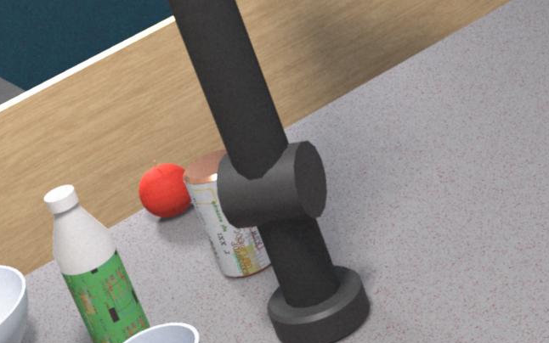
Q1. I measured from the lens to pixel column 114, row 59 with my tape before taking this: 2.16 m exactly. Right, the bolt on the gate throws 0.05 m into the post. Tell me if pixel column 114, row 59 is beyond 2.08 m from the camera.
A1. yep

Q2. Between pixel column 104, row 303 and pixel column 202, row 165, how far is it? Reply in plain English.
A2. It comes to 0.2 m.

